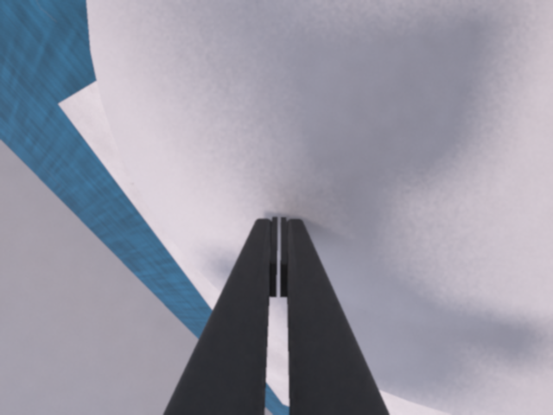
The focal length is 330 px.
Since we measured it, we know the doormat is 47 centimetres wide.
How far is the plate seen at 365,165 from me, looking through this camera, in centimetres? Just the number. 10.4
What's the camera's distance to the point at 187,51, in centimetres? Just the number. 10.3
